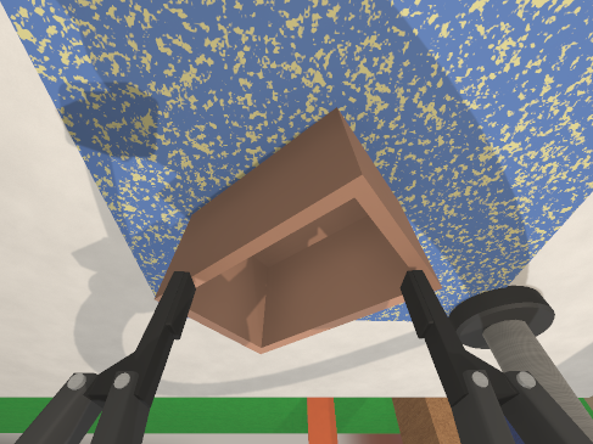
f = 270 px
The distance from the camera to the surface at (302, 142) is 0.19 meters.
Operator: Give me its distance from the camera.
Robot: 0.19 meters
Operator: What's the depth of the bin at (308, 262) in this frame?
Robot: 0.263 meters
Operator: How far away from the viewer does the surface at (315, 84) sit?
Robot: 0.181 meters
